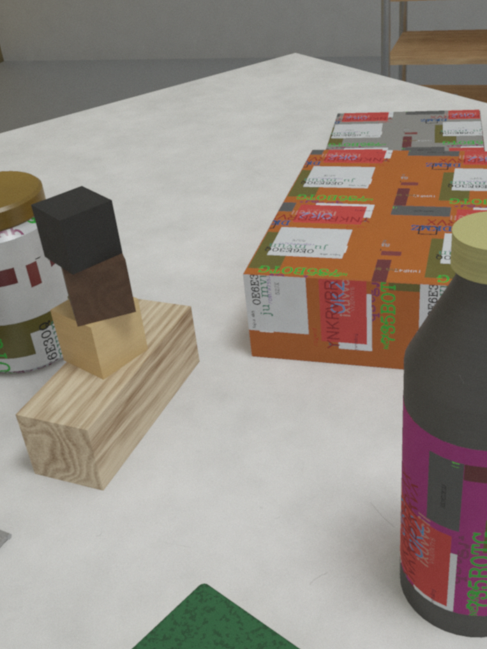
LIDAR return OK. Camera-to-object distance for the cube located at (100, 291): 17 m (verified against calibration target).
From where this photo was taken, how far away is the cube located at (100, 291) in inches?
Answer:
It looks closer to 16.8 inches, so I'd double-check that 17 m.
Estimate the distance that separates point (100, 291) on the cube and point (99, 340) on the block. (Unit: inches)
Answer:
1.2 inches
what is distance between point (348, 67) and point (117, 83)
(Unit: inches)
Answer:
99 inches
